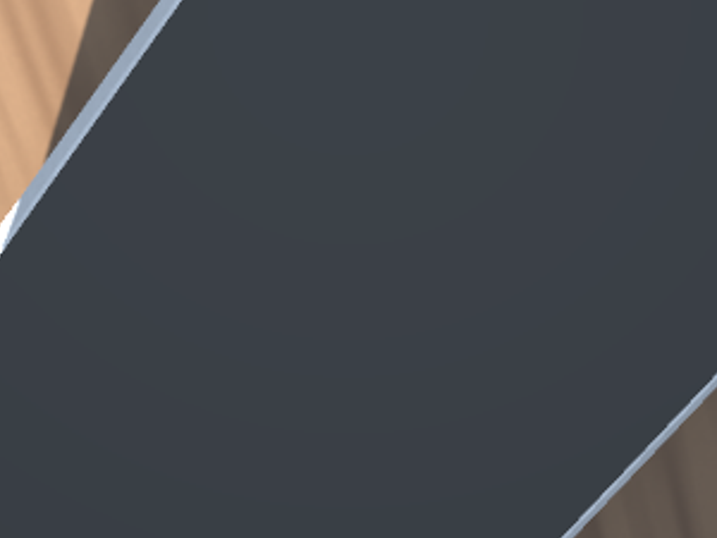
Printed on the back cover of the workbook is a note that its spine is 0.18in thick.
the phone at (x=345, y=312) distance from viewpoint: 4in
